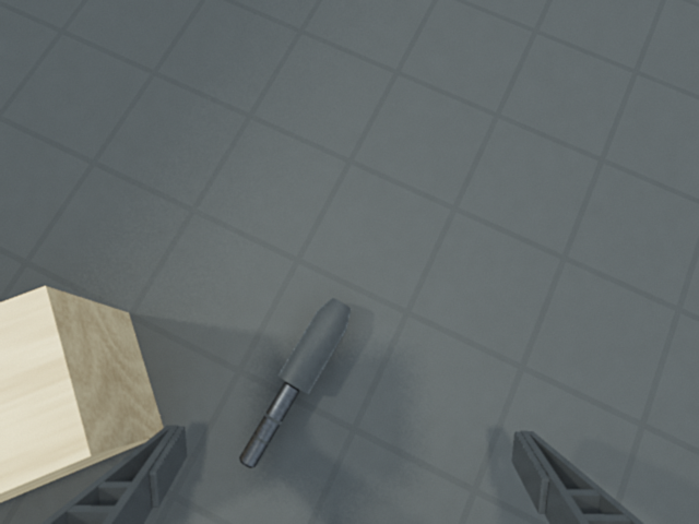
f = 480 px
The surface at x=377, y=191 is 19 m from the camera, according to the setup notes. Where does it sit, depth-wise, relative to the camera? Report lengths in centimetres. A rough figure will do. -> 19 m can't be right. It looks like about 19 centimeters.
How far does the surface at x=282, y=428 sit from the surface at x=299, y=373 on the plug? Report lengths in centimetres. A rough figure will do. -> 2 centimeters
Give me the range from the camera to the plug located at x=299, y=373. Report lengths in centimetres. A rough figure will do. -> 16 centimeters
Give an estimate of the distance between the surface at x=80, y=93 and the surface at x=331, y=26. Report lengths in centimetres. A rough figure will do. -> 11 centimeters
